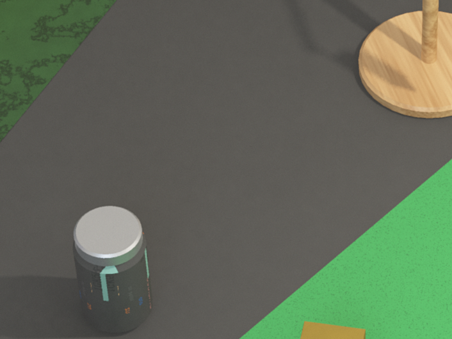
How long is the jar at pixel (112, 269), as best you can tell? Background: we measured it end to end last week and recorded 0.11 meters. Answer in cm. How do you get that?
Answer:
Physical size = 11.0 cm (your figure)
Answer: 11.0 cm
